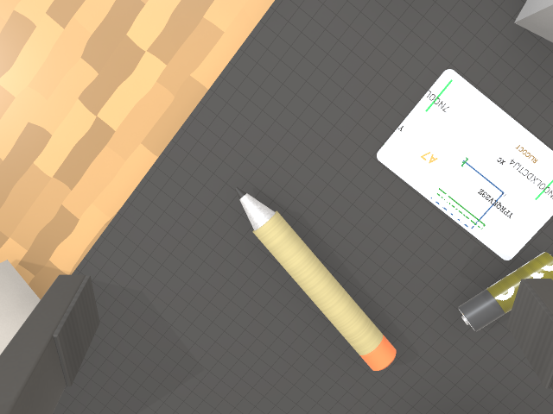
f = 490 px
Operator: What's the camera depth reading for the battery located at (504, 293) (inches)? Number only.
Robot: 9.2
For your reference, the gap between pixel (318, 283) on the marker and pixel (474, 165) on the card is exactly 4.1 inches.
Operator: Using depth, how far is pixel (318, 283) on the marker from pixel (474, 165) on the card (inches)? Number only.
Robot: 4.1
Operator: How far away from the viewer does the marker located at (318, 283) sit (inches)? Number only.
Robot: 10.2
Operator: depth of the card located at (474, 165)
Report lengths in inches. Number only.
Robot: 10.2
